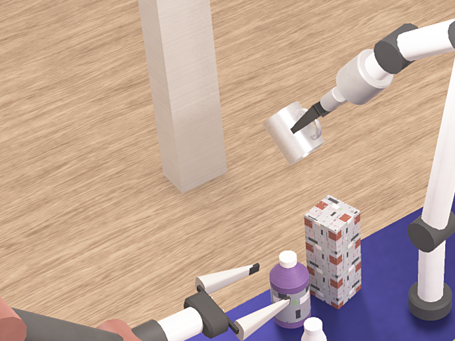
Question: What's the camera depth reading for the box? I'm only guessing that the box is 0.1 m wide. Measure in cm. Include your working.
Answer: True span ≈ 9.5 cm
Endpoints: (306, 253), (360, 250)
Apparent span = √((360 − 306)² + (253 − 250)²) = 54 px
Focal length ≈ 1350 px
Distance from the camera = focal length × true span ÷ apparent span = 1350 × 9.5 ÷ 54 = 237.5 cm
